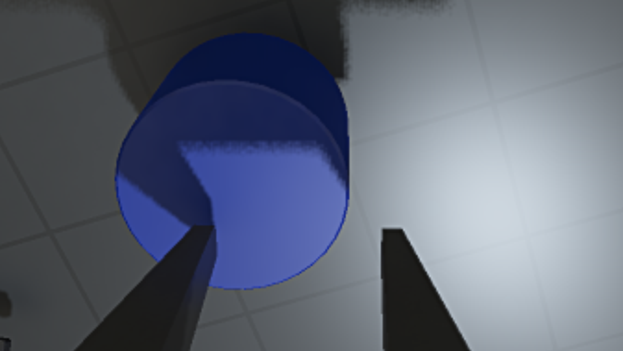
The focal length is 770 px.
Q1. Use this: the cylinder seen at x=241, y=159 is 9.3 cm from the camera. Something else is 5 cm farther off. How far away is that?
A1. 14.3 cm.

